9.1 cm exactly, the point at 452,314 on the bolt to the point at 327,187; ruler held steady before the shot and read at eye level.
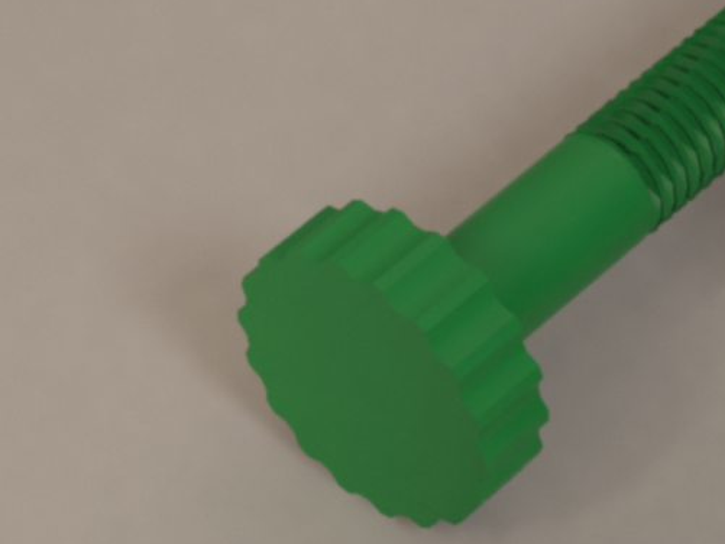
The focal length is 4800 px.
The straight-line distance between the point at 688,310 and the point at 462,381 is 8 cm.
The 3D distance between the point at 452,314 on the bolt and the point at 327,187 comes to 9.1 cm.
